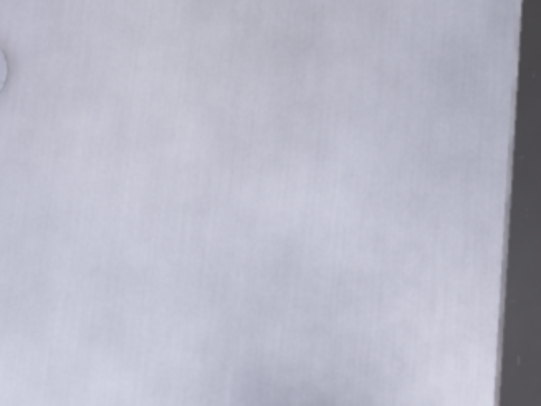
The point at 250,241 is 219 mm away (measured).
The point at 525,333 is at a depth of 1060 mm.
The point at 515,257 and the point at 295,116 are 926 mm apart.
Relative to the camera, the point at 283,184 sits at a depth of 222 mm.
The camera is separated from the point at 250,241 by 219 mm.
